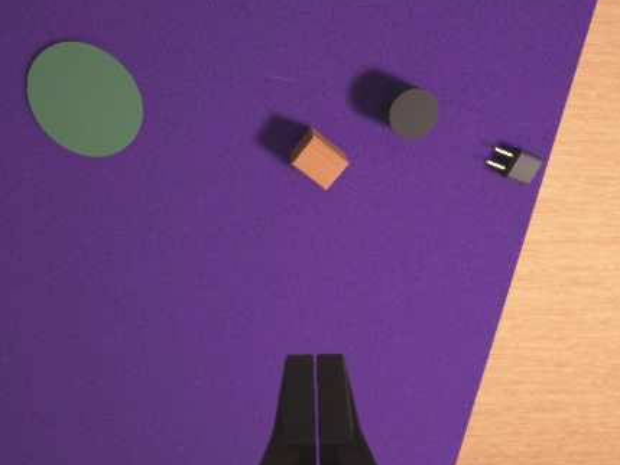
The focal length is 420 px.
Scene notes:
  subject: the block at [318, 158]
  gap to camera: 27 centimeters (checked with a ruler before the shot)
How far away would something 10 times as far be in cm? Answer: 270 centimeters.
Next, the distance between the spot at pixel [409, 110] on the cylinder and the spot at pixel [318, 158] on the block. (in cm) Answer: Roughly 6 centimeters.
